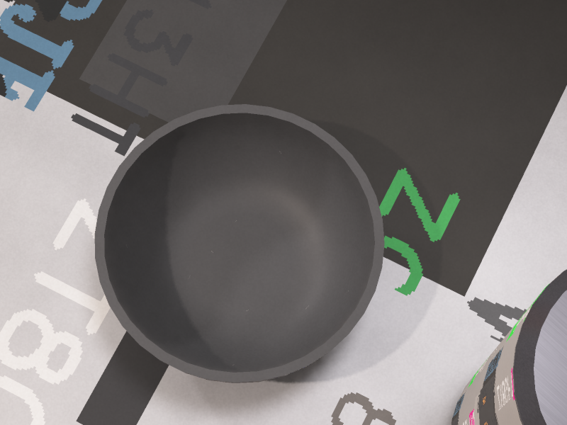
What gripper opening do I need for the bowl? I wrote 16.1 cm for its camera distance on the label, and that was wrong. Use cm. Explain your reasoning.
Depth ~ 41.4 cm
Edge pixels: (111, 179), (367, 307)
Size in the image = sqrt((367 - 111)**2 + (307 - 179)**2) = 286 px
Focal length ~ 1330 px
Physical size = depth * size in the image / focal length = 41.4 * 286 / 1330 = 8.9 cm
